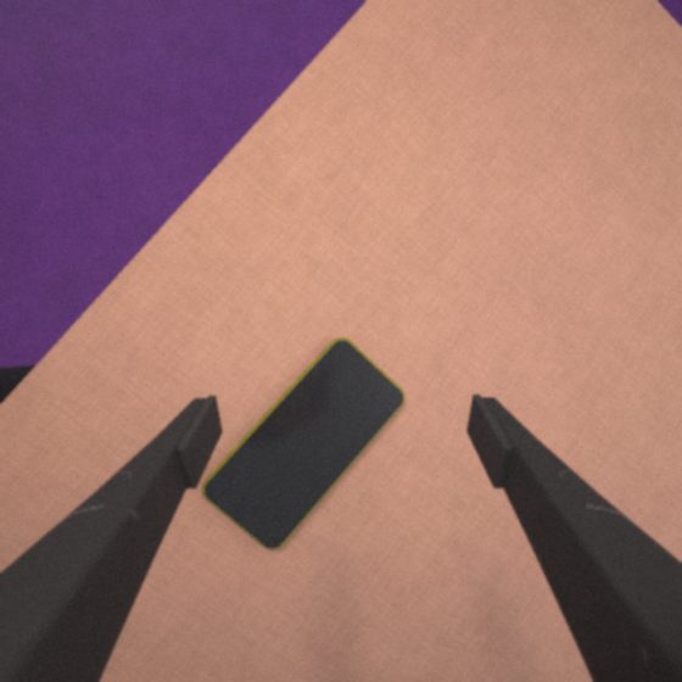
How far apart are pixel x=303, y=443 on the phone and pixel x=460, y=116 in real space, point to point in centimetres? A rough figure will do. Roughly 27 cm.
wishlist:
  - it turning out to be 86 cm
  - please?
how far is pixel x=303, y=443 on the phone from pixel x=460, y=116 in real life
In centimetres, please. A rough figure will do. Roughly 27 cm.
